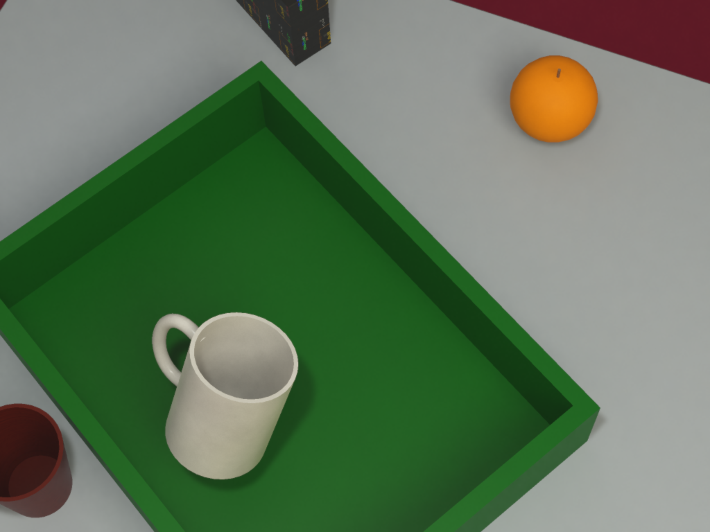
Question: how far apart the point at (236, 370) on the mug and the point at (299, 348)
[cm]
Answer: 10.7 centimetres

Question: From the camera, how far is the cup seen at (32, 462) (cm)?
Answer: 105.8 centimetres

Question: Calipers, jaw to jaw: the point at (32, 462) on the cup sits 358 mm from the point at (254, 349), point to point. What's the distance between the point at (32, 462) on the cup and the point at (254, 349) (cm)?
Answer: 35.8 centimetres

